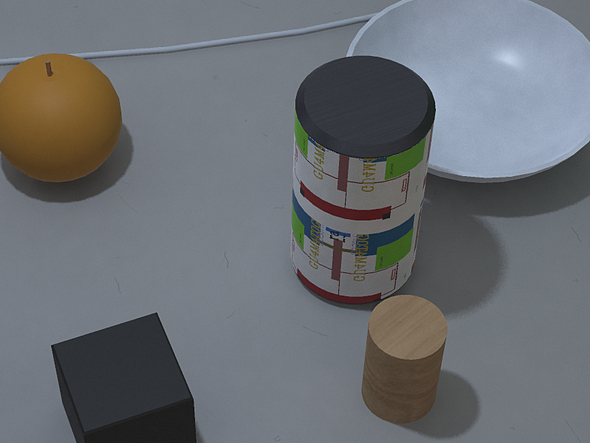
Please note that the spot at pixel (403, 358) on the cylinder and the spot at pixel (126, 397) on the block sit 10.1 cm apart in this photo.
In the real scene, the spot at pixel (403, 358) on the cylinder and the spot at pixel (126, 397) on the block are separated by 10.1 cm, point to point.
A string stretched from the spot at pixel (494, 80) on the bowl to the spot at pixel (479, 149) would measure 4.5 cm.
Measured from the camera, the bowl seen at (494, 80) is 66.7 cm away.
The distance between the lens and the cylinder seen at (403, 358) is 51.7 cm.
